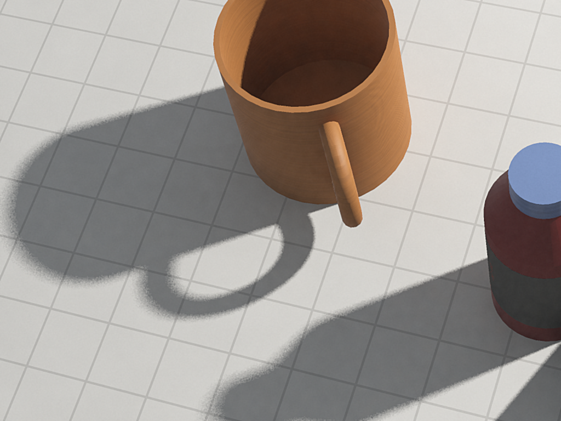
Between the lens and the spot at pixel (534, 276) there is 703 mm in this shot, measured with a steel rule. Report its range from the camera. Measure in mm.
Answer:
703 mm
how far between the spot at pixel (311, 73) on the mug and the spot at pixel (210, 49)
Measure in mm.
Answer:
55 mm
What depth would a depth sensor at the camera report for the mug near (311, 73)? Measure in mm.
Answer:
837 mm
